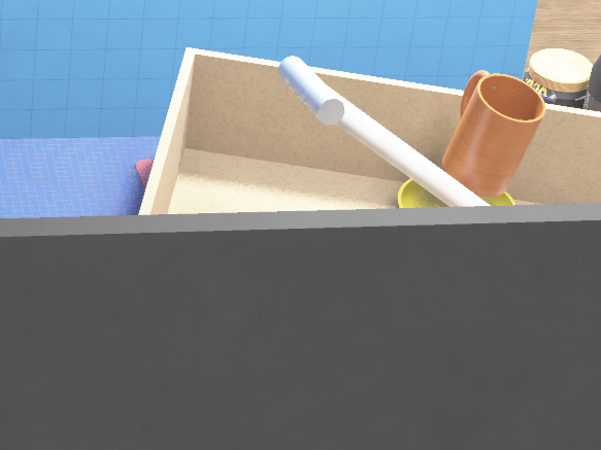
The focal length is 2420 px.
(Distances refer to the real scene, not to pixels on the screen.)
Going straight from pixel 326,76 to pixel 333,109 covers 0.3 metres.
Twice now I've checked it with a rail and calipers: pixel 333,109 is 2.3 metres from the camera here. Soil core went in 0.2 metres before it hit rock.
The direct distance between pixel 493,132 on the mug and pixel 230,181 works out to 0.3 metres.
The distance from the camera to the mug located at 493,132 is 2.4 metres.
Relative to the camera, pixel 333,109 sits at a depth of 2.3 metres.
